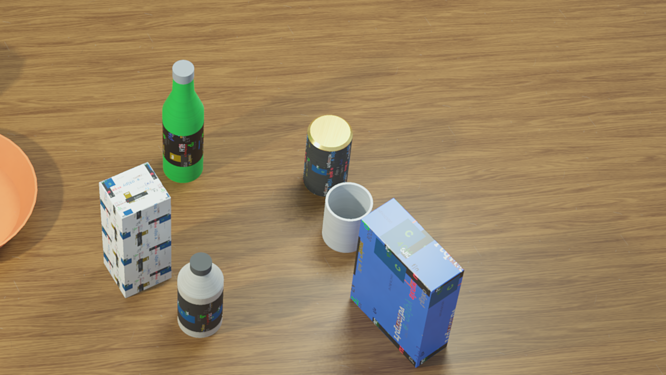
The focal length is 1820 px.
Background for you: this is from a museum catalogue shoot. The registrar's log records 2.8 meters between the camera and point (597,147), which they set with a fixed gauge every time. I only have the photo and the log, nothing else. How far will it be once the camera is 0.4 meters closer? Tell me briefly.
Going by the figure you gave, it's 2.4 meters.
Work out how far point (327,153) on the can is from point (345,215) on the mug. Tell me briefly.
It comes to 0.12 meters.
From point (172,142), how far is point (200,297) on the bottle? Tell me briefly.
Straight line: 0.27 meters.
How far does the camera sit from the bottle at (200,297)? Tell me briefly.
It's 2.47 meters away.
